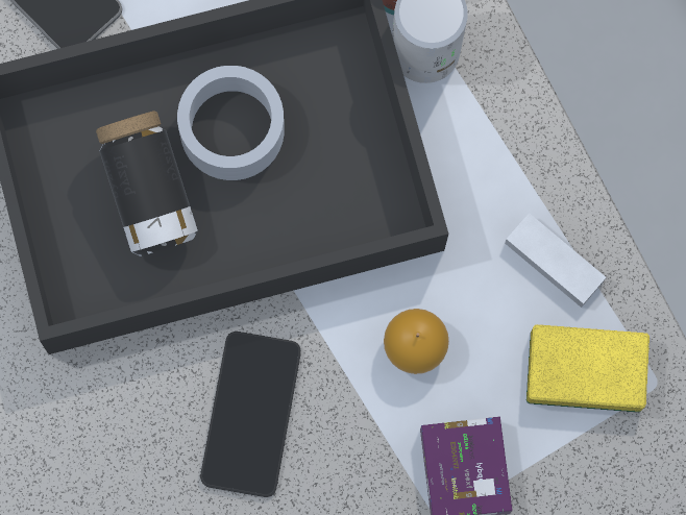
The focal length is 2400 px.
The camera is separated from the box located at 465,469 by 7.1 feet.
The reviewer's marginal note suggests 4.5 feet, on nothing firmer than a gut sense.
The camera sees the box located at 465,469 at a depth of 7.1 feet.
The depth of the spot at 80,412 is 7.2 feet.
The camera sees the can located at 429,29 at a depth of 7.1 feet.
